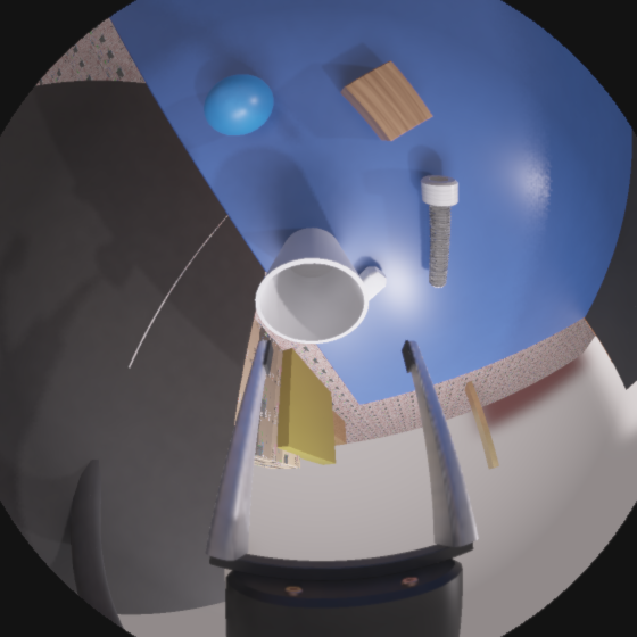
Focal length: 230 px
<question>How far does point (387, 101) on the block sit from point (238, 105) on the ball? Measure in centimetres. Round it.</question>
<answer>9 cm</answer>
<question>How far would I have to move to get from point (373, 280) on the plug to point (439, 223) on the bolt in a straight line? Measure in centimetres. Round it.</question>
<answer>8 cm</answer>
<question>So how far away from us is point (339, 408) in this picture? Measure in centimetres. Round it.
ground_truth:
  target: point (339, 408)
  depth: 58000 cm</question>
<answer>About 262 cm, going by the photo. Is 58000 cm a typo?</answer>
